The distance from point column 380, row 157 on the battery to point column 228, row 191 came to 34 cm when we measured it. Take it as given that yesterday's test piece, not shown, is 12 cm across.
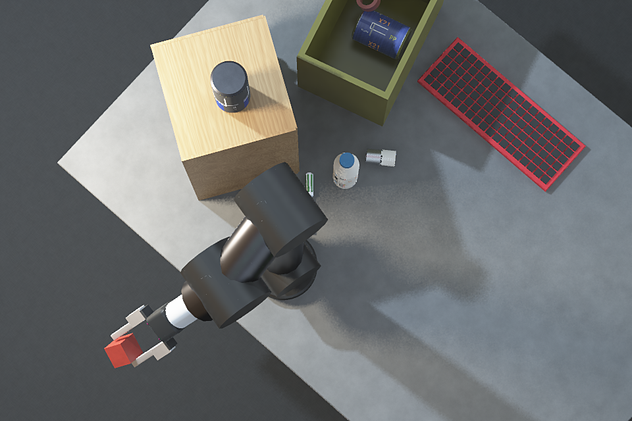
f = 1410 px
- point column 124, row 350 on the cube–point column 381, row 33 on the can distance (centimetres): 92
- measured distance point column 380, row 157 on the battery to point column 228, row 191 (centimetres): 34
